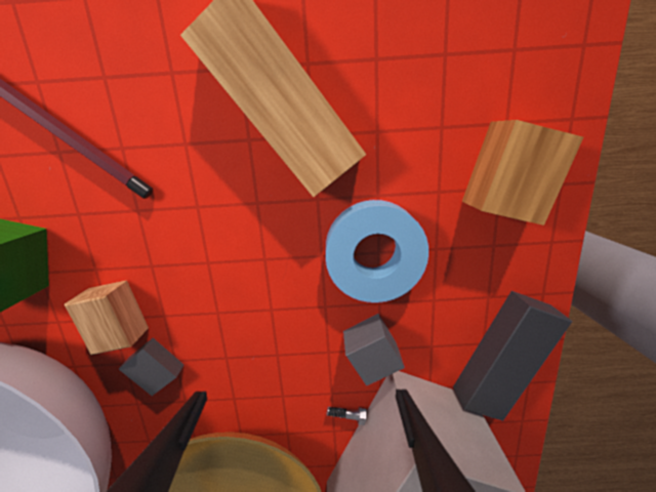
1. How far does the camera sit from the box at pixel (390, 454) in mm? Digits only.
224
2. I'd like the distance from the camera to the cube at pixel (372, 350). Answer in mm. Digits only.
228
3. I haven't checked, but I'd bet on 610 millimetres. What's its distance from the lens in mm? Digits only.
228
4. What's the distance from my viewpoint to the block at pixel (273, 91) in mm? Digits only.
179
